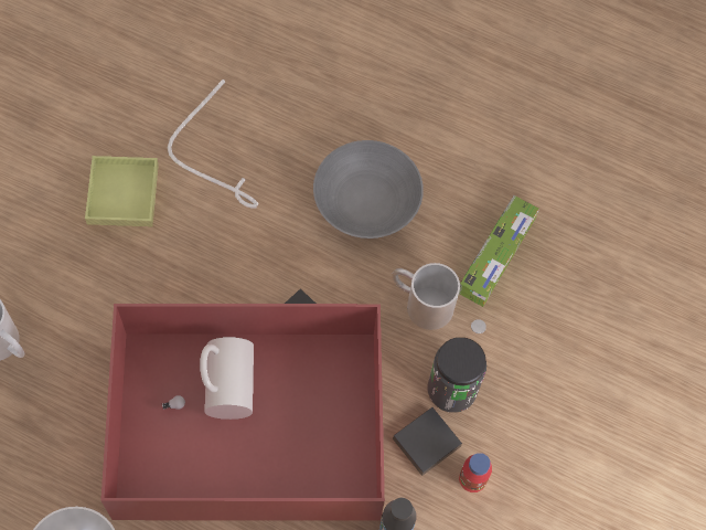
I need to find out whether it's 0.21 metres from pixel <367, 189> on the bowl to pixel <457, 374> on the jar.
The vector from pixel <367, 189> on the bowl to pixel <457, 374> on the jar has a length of 0.41 metres.
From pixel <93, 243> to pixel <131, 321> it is 0.19 metres.
